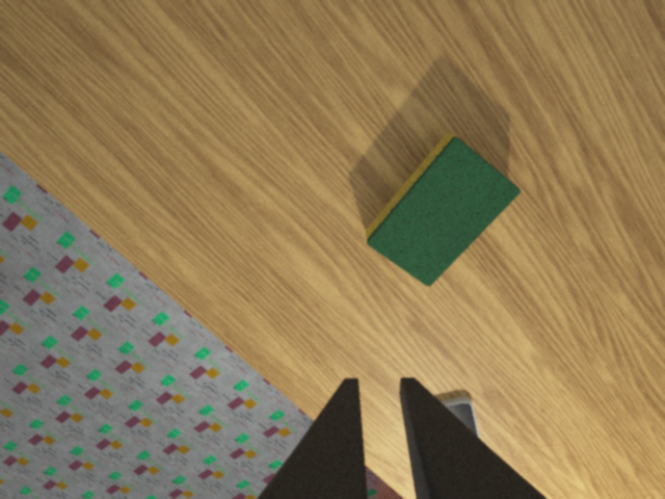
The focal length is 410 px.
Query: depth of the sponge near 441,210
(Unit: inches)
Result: 12.5 in.
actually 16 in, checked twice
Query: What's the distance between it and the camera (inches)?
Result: 16 in.
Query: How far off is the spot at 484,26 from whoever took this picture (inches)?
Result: 14.6 in.
